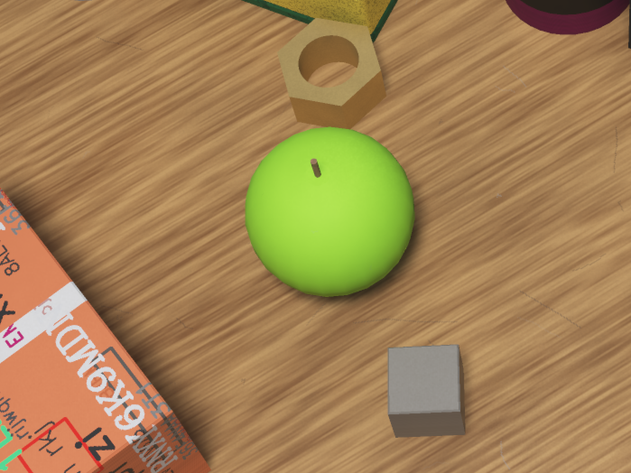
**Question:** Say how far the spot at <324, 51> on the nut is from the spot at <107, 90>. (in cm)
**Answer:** 9.6

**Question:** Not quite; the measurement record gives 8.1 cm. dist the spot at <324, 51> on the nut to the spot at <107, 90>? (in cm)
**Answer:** 8.1

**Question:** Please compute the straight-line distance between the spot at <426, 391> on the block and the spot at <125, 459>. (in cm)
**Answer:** 9.4

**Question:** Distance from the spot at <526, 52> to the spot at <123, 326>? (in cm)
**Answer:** 17

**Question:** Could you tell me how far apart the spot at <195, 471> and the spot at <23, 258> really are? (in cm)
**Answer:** 8.6

